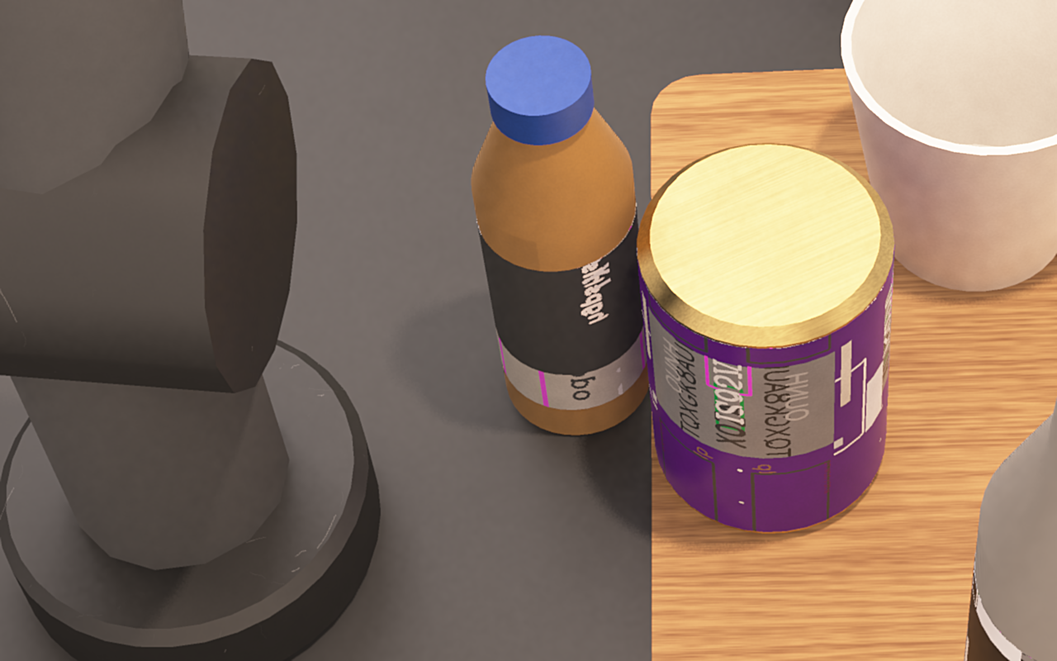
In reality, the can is 3 in wide.
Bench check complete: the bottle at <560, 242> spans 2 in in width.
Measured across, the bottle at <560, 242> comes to 2 in.
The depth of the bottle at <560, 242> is 31 in.
